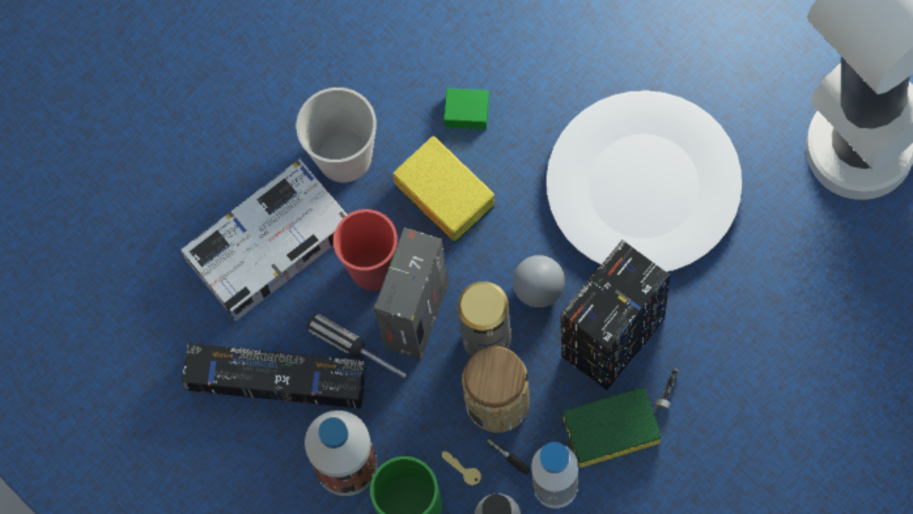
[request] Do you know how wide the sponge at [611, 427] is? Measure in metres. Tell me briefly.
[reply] I'd put it at 0.06 m.
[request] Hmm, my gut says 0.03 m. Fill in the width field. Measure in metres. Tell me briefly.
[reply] It's about 0.06 m across.
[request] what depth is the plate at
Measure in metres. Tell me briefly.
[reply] 2.69 m.
